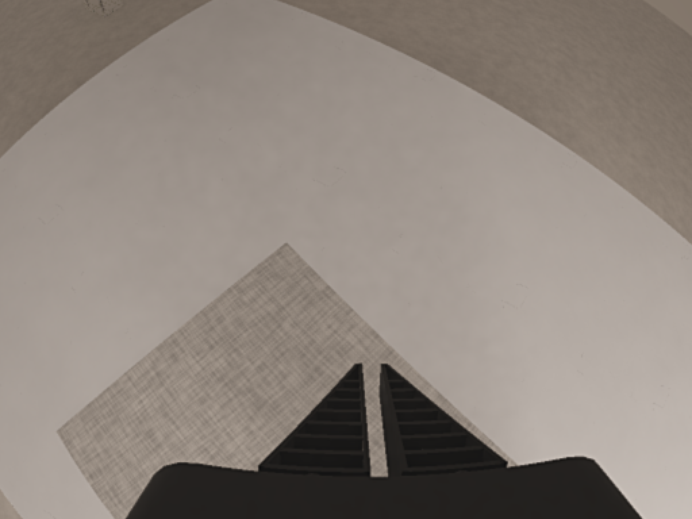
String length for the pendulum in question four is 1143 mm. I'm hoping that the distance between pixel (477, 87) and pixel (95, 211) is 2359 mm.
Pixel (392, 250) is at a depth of 403 mm.
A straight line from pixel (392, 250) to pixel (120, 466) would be 340 mm long.
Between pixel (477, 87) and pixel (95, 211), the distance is 1477 mm.
